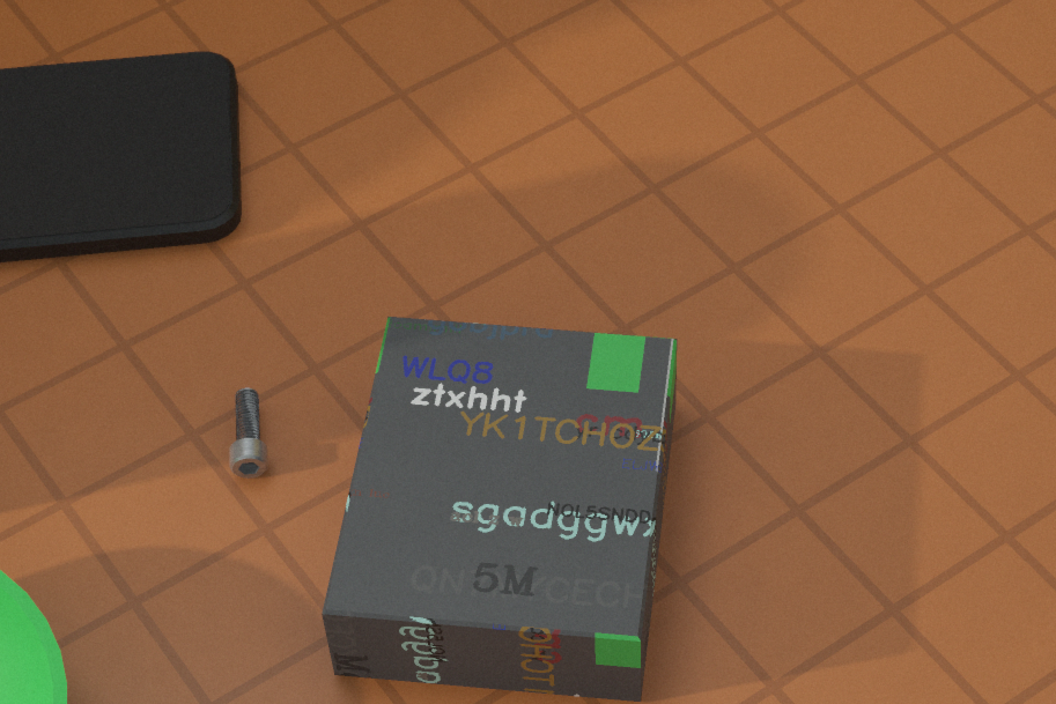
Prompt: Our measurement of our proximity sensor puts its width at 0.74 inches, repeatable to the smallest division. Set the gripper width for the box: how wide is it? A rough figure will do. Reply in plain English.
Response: About 3 inches.

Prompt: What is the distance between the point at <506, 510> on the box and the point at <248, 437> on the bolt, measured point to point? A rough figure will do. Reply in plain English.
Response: Estimated: 3 inches.

